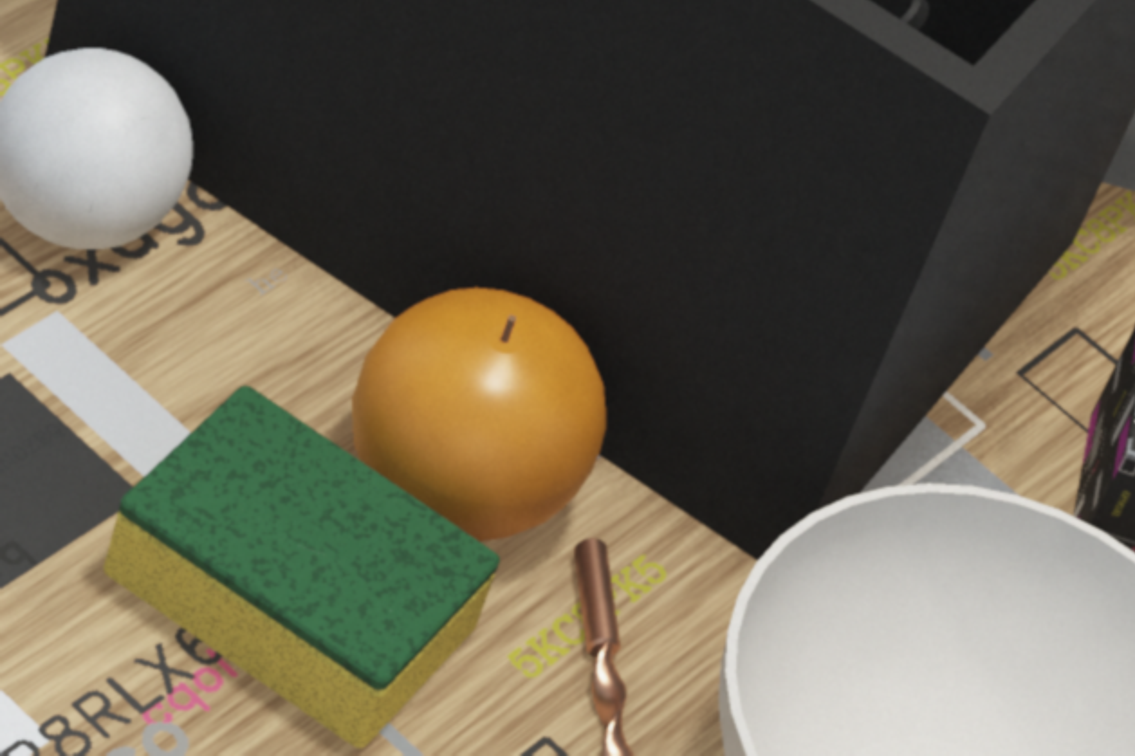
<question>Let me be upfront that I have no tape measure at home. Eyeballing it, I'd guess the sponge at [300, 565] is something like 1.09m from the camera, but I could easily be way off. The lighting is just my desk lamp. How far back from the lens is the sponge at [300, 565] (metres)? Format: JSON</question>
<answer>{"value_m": 1.31}</answer>
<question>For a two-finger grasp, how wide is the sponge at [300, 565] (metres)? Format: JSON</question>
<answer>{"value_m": 0.07}</answer>
